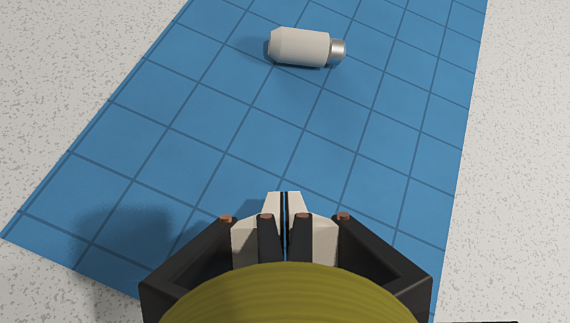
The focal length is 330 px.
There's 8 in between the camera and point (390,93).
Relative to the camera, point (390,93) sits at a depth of 8 in.
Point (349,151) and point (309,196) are 1.4 in apart.
